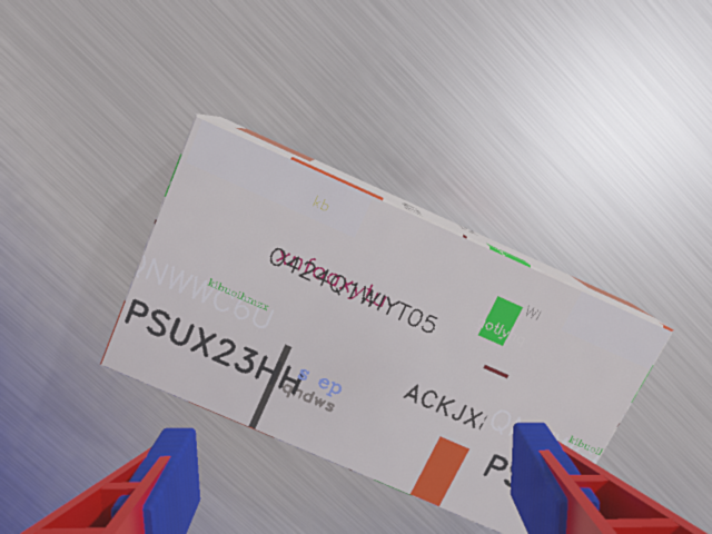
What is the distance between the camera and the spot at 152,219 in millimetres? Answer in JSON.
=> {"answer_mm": 253}
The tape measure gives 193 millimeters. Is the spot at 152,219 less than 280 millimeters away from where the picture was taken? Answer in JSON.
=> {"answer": true}
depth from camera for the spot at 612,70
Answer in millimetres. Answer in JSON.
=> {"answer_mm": 181}
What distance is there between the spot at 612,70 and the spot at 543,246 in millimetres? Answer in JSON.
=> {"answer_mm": 54}
